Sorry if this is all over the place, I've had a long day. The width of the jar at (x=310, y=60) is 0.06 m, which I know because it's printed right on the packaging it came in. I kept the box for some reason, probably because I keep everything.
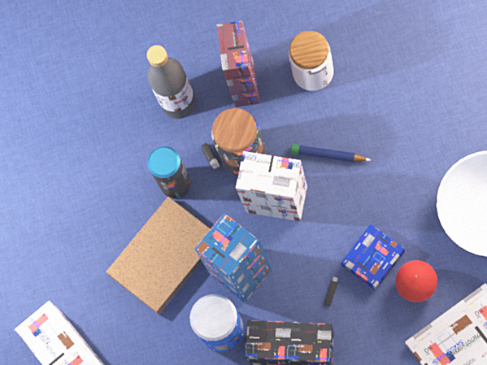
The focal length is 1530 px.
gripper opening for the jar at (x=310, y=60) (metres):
0.06
